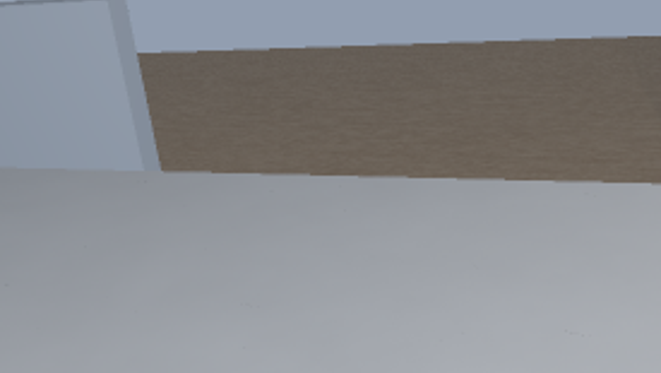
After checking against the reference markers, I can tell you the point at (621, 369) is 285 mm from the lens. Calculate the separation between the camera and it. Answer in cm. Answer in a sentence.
It's 28.5 centimetres away.
